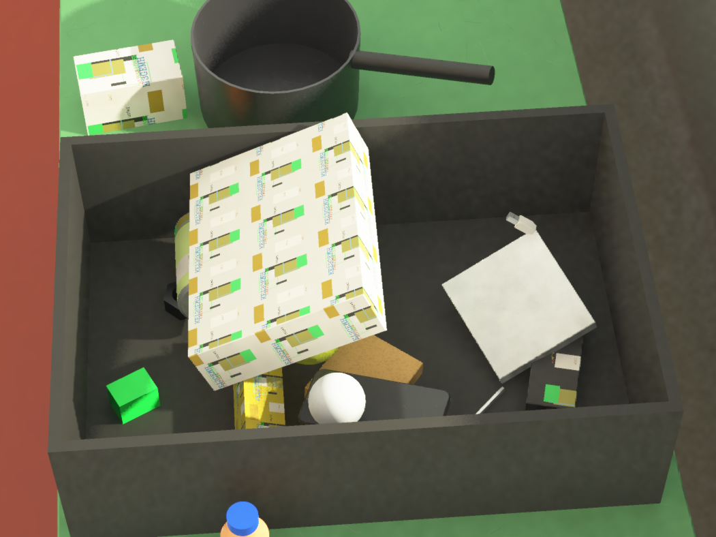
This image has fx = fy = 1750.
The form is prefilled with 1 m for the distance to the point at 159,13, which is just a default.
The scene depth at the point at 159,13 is 2.2 m.
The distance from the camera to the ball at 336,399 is 1.7 m.
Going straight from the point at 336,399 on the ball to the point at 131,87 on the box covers 0.6 m.
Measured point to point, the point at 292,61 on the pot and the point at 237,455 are 0.7 m apart.
